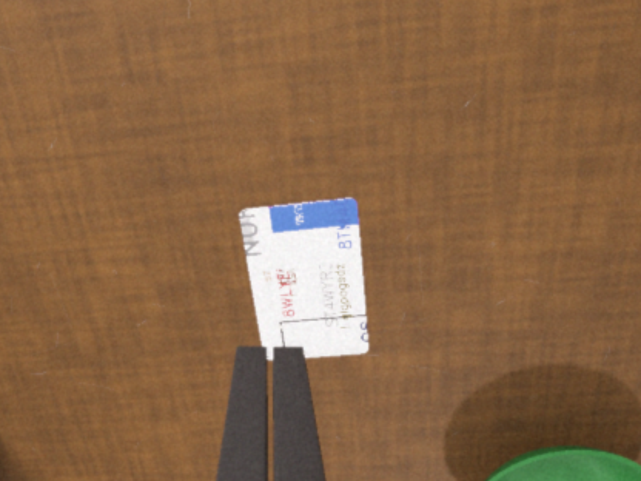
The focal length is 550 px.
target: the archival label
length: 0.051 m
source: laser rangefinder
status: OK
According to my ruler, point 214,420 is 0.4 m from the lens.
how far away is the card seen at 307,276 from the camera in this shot 0.348 m.
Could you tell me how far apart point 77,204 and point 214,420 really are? 0.186 m
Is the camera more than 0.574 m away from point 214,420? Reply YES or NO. NO
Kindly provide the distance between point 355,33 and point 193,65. I get 0.087 m.
